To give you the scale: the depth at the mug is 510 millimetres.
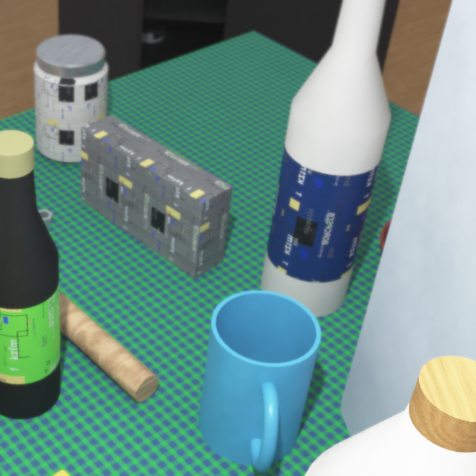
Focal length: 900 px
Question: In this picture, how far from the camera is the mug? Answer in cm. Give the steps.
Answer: Depth = 51.0 cm (your figure)
No estimate is needed, so the answer is 51.0 cm.
